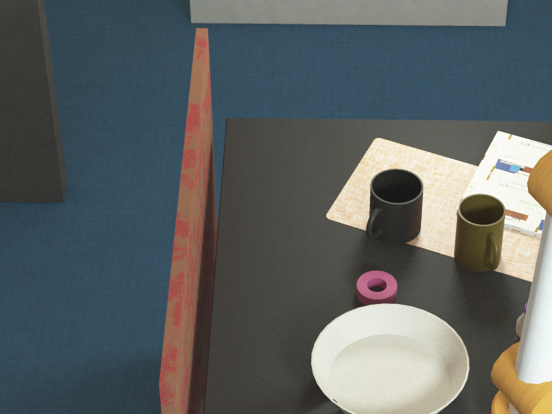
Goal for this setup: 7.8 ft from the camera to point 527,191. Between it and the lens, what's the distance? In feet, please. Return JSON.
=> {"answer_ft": 9.6}
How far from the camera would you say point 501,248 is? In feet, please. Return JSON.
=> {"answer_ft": 9.2}
